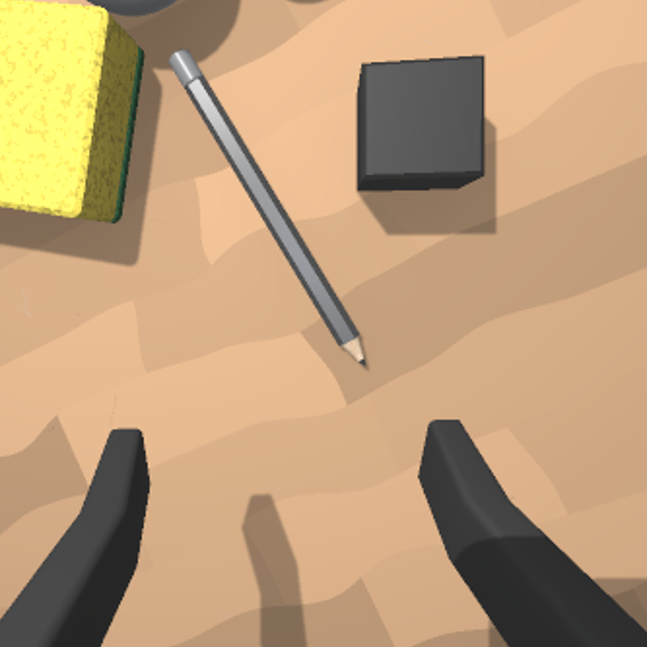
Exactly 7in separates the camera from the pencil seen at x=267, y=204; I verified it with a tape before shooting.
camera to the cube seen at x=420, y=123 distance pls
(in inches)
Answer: 5.9
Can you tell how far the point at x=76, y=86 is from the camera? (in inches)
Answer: 5.8
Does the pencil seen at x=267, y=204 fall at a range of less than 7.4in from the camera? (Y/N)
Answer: Y
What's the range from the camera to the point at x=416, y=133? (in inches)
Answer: 5.9
